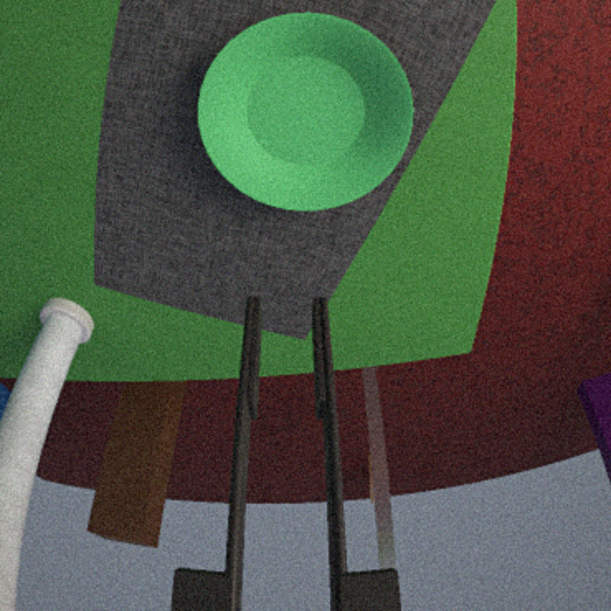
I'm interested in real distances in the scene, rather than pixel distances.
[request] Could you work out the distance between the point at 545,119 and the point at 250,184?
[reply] About 126.4cm.
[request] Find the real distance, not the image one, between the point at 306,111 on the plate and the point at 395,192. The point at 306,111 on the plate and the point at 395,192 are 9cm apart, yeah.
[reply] It comes to 9cm.
